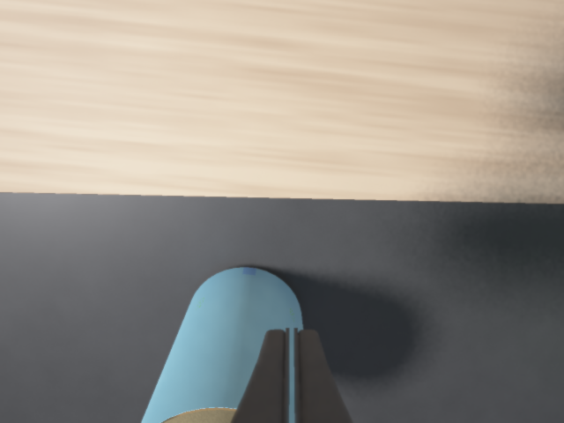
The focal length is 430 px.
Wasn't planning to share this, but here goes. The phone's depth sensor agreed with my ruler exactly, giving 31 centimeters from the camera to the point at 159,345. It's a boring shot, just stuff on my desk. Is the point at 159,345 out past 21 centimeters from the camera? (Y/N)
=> Y
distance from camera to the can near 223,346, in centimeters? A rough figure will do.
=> 20
